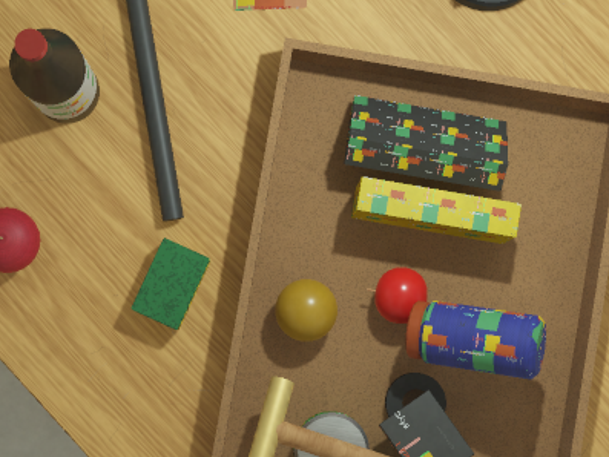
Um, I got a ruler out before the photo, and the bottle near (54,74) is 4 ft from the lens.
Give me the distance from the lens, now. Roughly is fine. 4 ft
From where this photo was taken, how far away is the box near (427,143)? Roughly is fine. 4 ft
